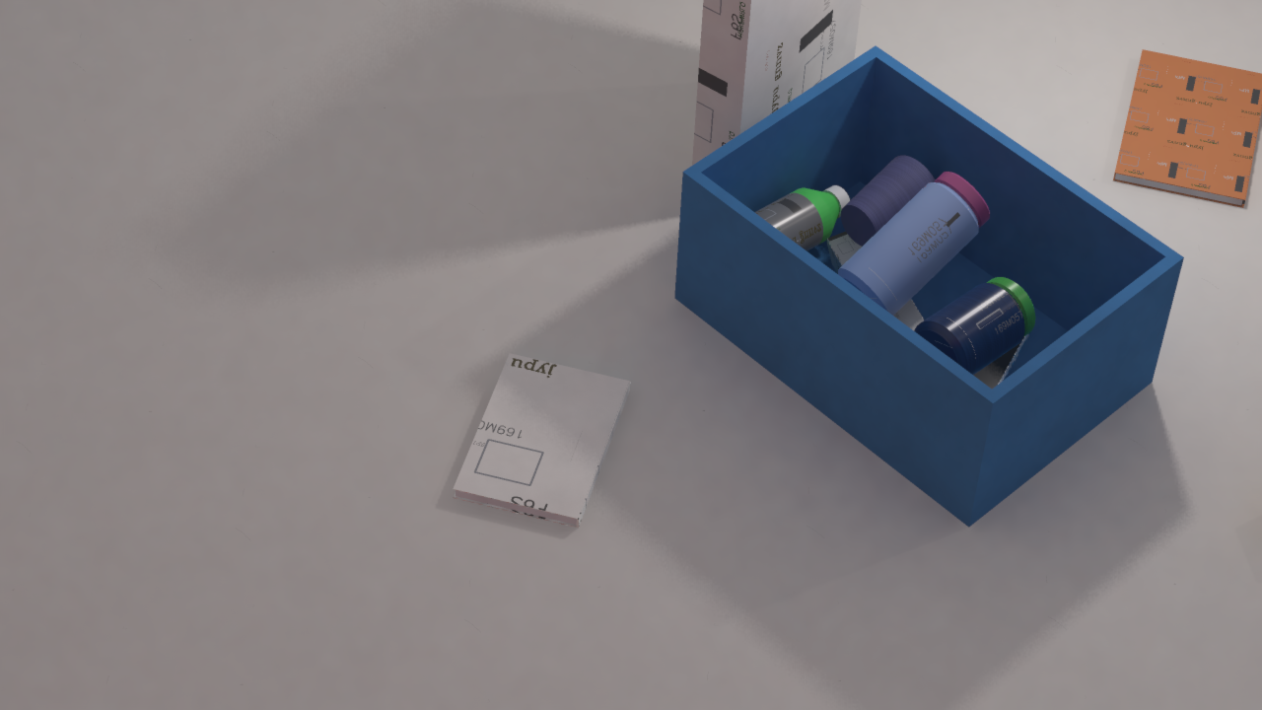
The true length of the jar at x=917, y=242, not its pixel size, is 0.14 m.
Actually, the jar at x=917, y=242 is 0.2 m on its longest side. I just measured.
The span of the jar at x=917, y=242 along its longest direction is 0.2 m.
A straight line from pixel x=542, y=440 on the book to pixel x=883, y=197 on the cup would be 0.56 m long.
